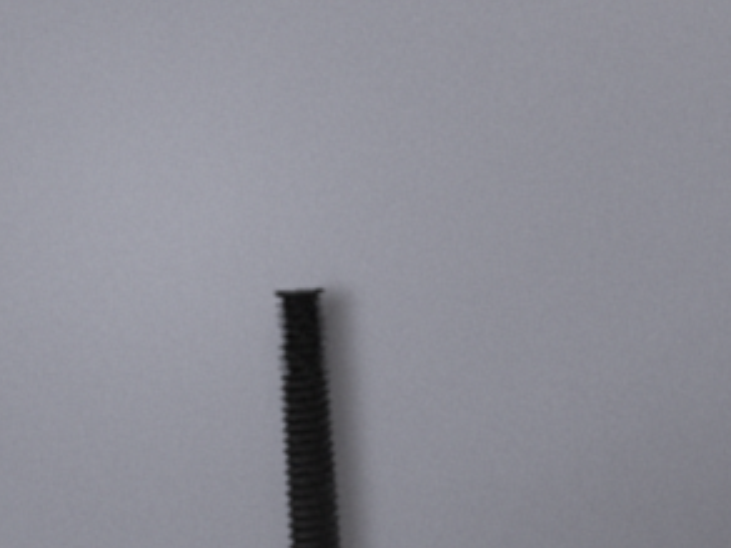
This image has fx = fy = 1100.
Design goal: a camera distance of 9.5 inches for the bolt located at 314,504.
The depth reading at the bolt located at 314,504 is 8 inches.
